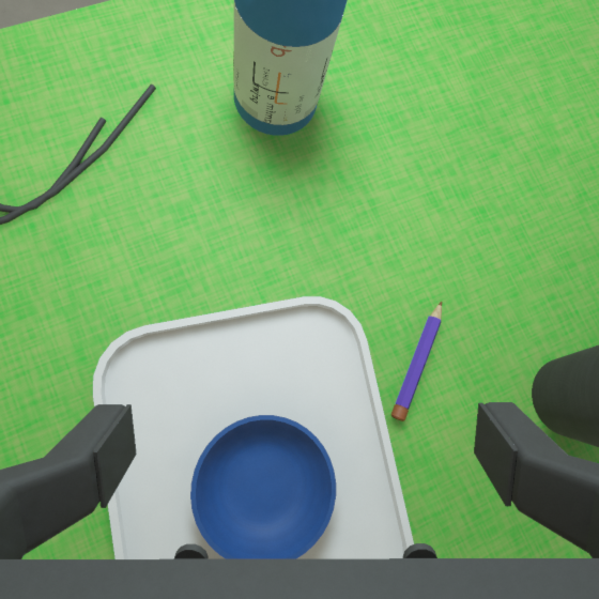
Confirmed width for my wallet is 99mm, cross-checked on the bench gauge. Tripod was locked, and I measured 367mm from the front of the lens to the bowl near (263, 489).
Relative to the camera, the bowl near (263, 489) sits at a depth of 367mm.
